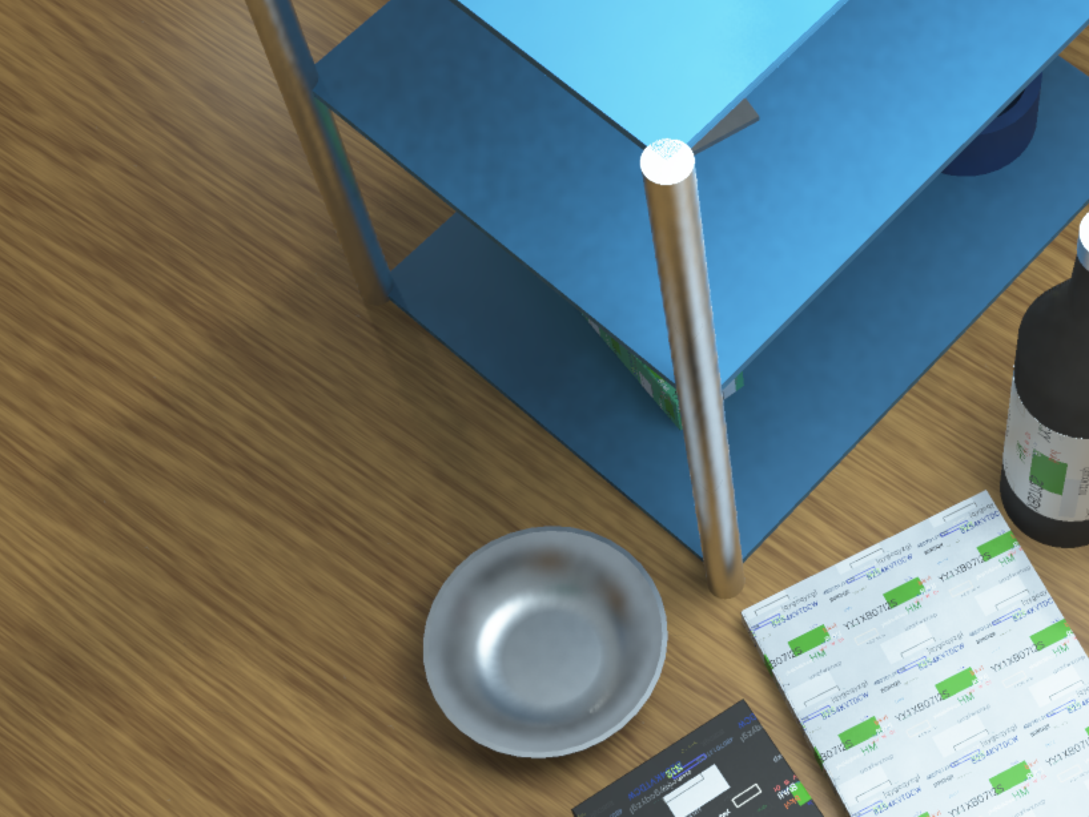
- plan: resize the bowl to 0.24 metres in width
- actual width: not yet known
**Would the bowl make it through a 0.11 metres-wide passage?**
No.

